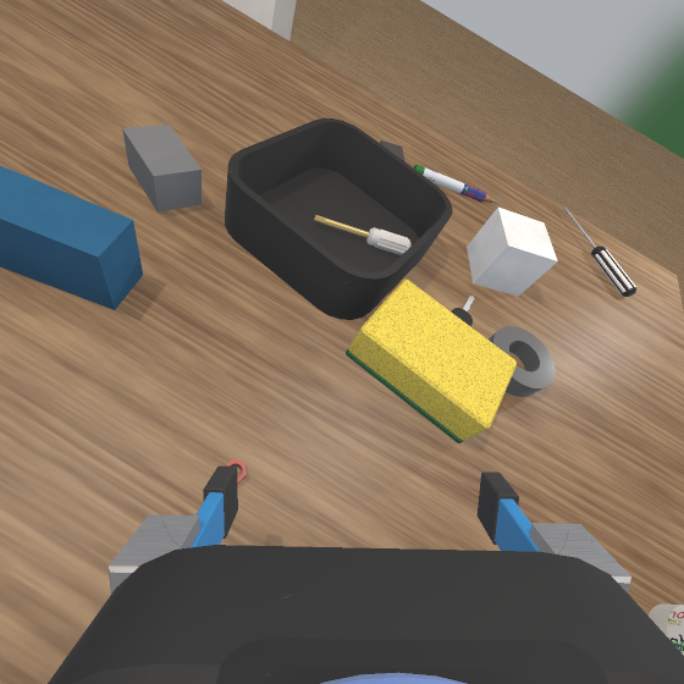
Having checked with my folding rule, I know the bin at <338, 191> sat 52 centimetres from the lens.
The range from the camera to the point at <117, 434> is 29 centimetres.
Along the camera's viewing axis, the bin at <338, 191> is 52 centimetres out.
